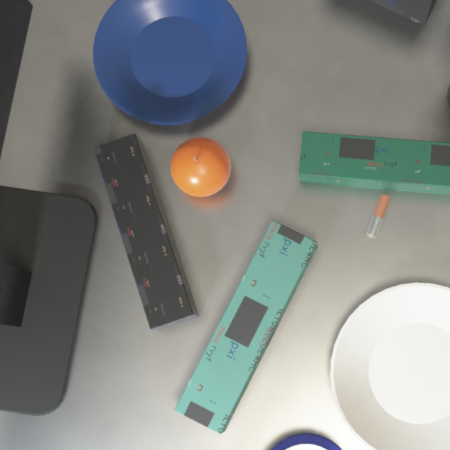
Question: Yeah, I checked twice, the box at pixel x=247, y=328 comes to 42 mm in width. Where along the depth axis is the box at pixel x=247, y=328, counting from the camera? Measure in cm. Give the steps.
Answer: True span = 4.2 cm (from the question)
Edges: (223, 315), (271, 339)
Span in pixels = sqrt((271 - 223)**2 + (339 - 315)**2) = 54 px
Focal length ~ 850 px
Distance = focal length * true span / span in pixels = 850 * 4.2 / 54 = 66.1 cm
